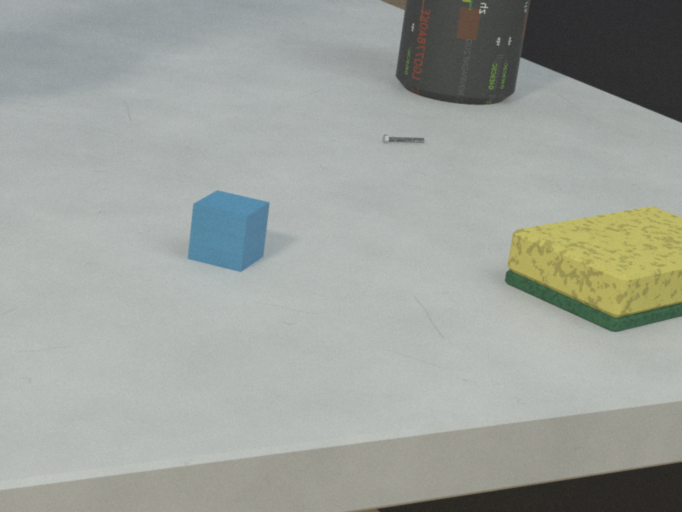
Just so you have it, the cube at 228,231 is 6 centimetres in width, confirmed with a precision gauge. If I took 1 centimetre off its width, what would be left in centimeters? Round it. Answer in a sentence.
That would be 5 centimetres.
